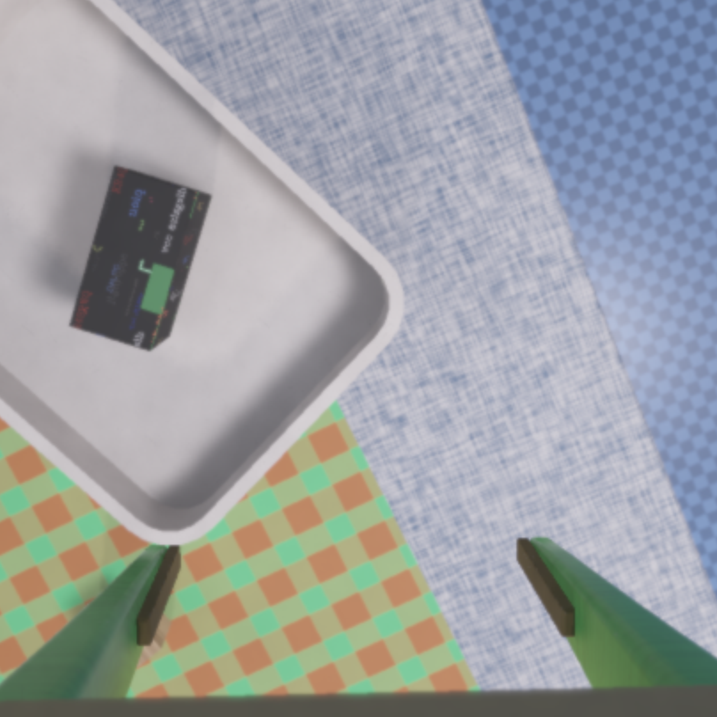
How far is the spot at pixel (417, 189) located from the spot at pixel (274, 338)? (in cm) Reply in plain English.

Straight-line distance, the spot at pixel (417, 189) to the spot at pixel (274, 338): 9.9 cm.

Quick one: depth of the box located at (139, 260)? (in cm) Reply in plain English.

The distance between the lens and the box located at (139, 260) is 34.6 cm.

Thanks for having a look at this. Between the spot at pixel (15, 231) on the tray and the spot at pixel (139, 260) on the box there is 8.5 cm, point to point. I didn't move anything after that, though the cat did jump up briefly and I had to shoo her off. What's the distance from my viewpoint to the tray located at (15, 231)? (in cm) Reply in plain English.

The depth of the tray located at (15, 231) is 38.7 cm.

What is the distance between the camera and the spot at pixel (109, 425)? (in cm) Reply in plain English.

The camera sees the spot at pixel (109, 425) at a depth of 40.4 cm.

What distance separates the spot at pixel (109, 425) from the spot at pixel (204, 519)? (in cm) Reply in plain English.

The vector from the spot at pixel (109, 425) to the spot at pixel (204, 519) has a length of 6.9 cm.

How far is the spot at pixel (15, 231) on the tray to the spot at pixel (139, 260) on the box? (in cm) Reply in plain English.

The spot at pixel (15, 231) on the tray and the spot at pixel (139, 260) on the box are 8.5 cm apart.

